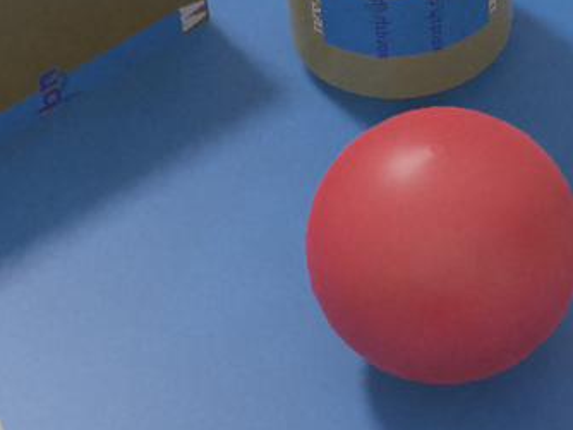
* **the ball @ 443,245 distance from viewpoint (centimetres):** 51
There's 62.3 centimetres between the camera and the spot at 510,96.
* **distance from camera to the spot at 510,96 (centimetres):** 62.3
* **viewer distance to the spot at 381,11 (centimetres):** 59.5
